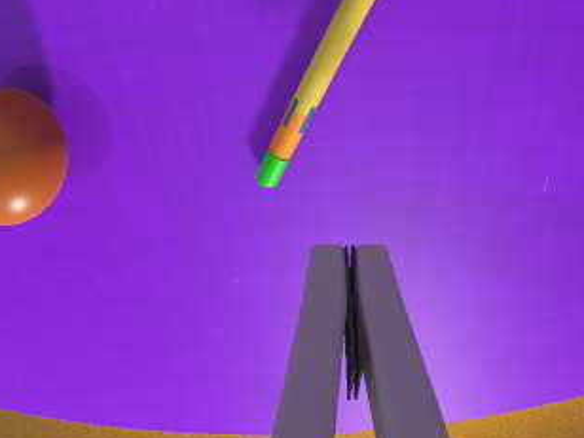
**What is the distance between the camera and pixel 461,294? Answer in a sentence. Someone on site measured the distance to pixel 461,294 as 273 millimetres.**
It's 273 millimetres.

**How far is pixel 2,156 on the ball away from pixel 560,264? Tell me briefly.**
296 millimetres

